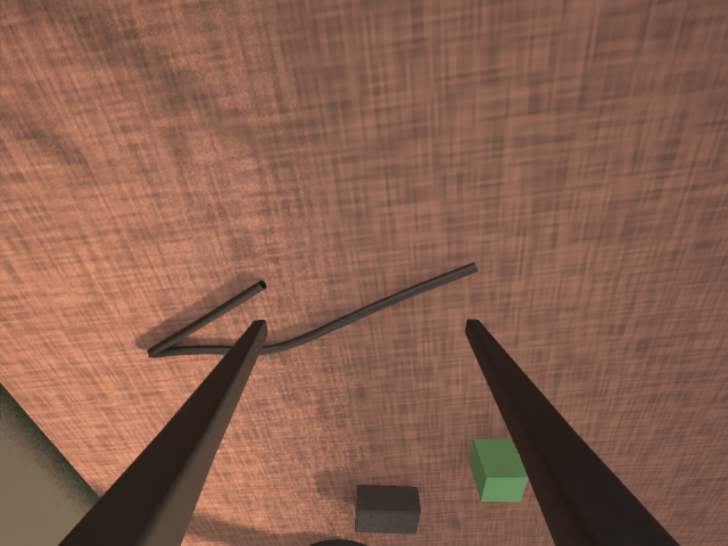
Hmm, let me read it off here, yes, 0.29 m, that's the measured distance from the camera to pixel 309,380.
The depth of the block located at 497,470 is 0.294 m.
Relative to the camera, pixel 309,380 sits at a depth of 0.29 m.
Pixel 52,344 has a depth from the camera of 0.274 m.
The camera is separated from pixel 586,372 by 0.282 m.
